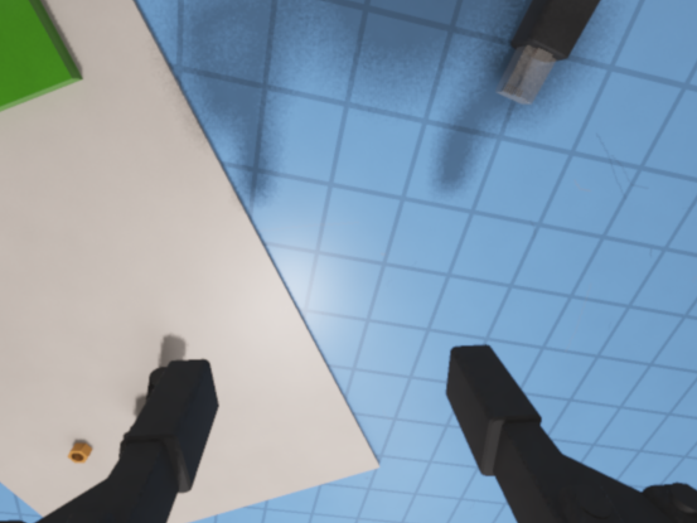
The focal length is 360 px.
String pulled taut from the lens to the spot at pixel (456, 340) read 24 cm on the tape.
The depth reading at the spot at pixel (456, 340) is 24 cm.
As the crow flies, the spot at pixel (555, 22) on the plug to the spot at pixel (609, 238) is 12.7 cm.
